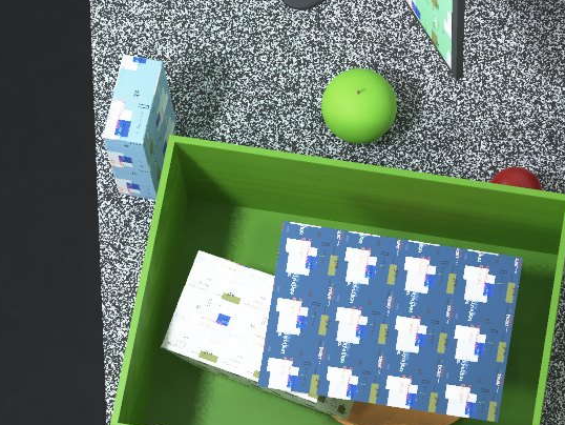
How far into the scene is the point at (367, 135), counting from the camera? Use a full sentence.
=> The point at (367, 135) has a depth from the camera of 3 metres.
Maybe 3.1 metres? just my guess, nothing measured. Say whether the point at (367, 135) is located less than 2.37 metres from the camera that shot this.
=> No
